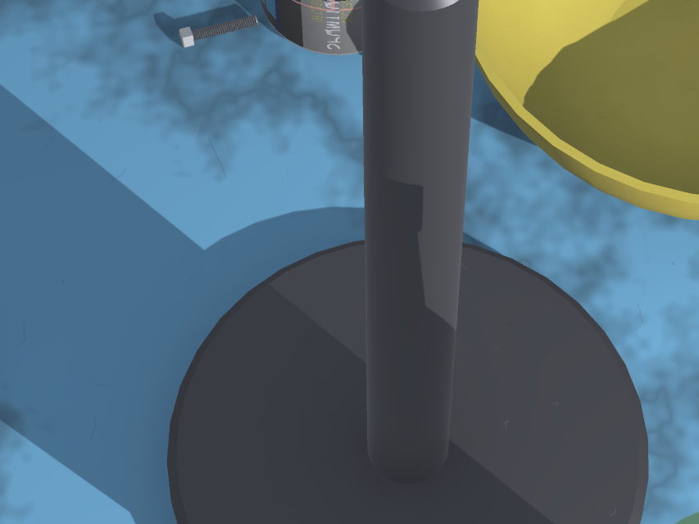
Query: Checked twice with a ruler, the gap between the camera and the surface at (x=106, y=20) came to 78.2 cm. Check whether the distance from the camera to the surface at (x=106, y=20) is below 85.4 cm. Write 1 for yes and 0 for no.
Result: 1
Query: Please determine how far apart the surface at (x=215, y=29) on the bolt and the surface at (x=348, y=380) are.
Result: 13.7 cm
